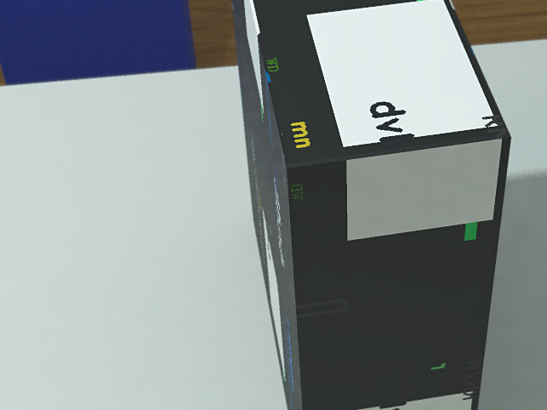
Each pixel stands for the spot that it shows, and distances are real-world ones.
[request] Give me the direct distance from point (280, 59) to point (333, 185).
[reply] The distance is about 4.4 centimeters.
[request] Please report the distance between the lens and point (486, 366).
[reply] It's about 46.8 centimeters away.
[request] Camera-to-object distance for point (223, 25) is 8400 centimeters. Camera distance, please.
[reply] I think there's been a mix-up: it looks like 212.1 centimeters, not 8400 centimeters.
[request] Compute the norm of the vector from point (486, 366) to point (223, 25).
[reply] Straight line: 171.1 centimeters.
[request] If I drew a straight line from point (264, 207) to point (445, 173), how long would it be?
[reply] Around 12.9 centimeters, point to point.
